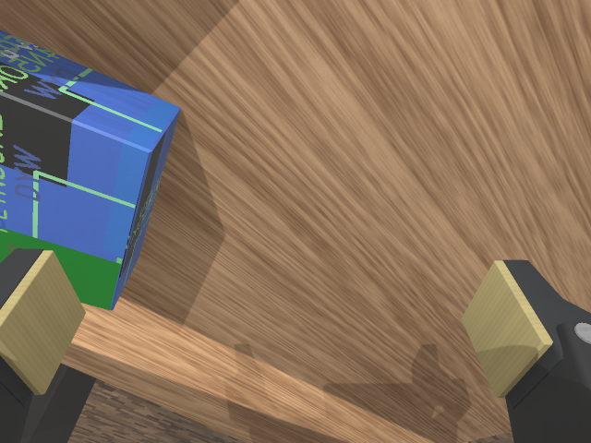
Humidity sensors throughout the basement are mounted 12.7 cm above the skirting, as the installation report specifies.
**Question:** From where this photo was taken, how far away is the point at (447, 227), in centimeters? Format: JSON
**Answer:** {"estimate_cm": 18.1}

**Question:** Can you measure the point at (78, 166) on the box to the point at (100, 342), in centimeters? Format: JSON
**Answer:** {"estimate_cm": 18.2}

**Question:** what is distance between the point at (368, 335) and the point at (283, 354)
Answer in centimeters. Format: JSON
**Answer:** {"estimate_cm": 6.3}

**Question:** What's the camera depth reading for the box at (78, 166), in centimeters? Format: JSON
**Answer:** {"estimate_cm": 12.1}

